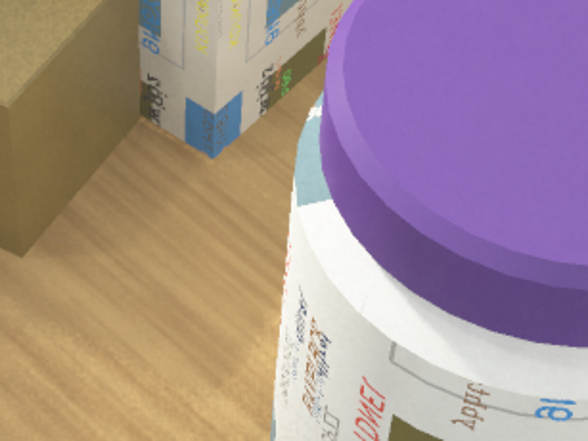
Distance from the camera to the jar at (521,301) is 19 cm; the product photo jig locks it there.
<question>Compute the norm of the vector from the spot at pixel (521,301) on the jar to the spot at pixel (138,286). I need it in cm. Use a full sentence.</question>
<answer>In the real scene, the spot at pixel (521,301) on the jar and the spot at pixel (138,286) are separated by 13.7 cm, point to point.</answer>
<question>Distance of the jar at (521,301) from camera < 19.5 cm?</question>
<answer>Yes</answer>
